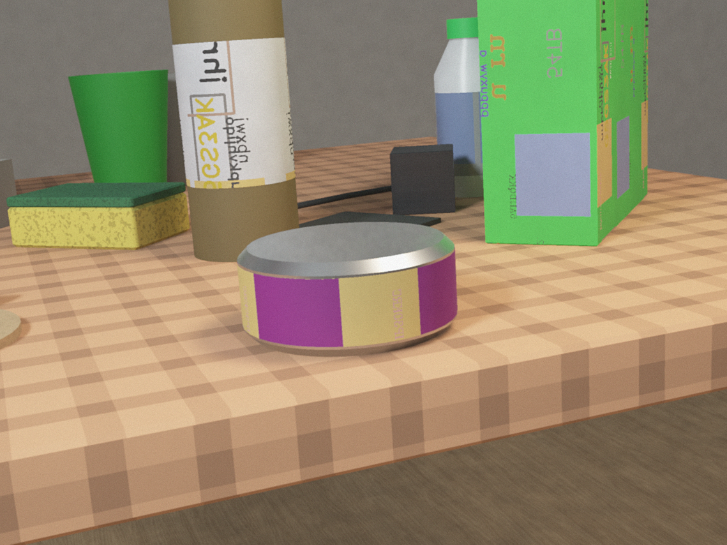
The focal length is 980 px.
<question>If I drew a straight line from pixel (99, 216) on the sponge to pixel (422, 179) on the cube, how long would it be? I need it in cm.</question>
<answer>20 centimetres.</answer>
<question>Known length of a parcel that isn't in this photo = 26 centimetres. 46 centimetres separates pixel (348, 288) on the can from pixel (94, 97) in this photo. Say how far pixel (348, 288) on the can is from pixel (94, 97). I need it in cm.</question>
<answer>46 centimetres.</answer>
